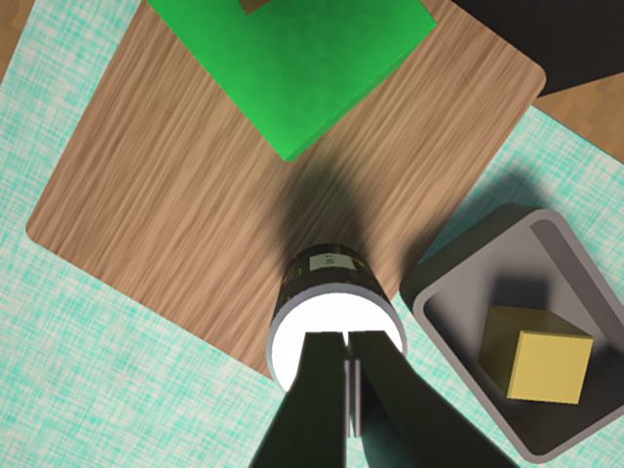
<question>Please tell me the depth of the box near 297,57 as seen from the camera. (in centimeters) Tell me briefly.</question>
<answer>Roughly 19 cm from the viewpoint.</answer>
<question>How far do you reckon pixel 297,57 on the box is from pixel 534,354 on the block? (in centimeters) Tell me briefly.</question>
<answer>About 24.1 cm apart.</answer>
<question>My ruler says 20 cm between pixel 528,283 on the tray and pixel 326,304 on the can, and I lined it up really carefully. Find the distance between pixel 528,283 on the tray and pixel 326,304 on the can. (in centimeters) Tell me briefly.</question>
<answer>From what you told me, 20 cm.</answer>
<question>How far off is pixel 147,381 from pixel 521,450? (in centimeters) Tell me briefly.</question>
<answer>Straight line: 30.1 cm.</answer>
